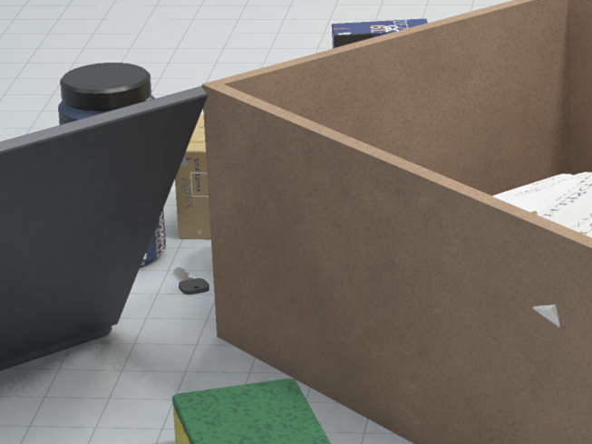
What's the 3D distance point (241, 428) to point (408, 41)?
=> ~0.33 m.
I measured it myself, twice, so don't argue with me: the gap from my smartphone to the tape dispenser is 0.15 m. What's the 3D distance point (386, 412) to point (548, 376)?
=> ~0.16 m.
